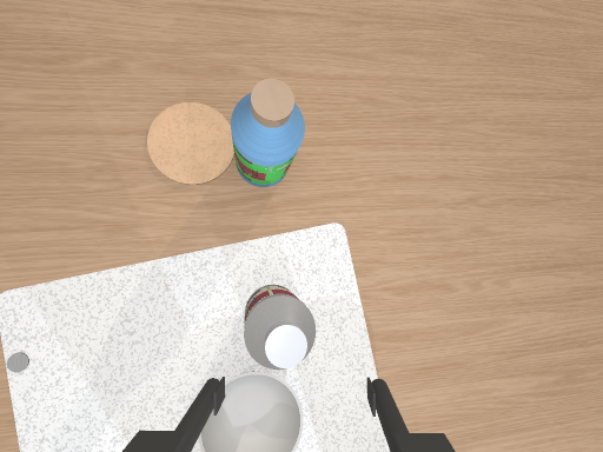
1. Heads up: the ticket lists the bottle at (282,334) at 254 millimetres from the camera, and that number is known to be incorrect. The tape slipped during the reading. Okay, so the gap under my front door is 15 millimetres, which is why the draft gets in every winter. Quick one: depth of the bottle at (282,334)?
216 millimetres
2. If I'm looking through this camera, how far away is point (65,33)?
329 millimetres
